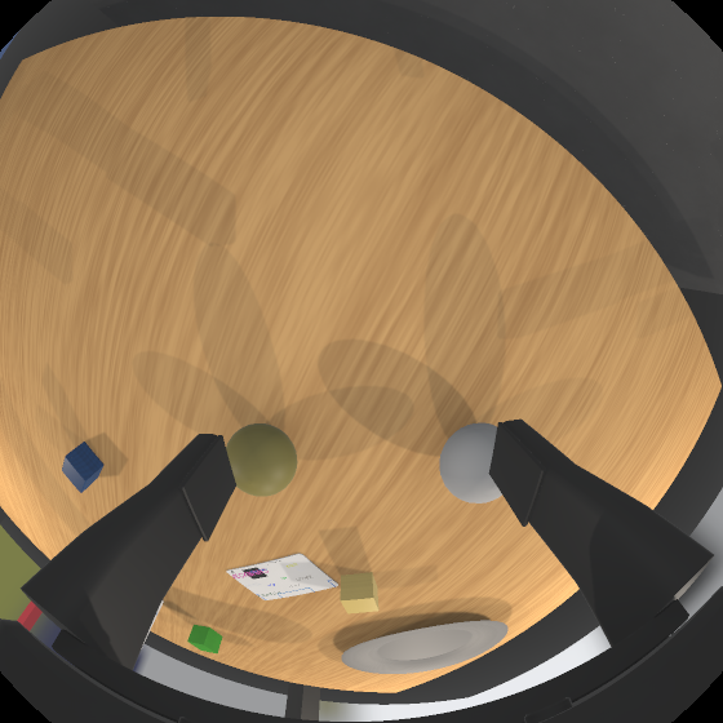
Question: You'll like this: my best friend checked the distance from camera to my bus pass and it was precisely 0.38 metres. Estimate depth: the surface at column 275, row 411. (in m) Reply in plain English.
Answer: Along the camera's viewing axis, the surface at column 275, row 411 is 0.154 metres out.

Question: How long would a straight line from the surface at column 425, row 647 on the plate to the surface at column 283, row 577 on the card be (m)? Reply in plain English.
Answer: The distance from the surface at column 425, row 647 on the plate to the surface at column 283, row 577 on the card is 0.24 metres.

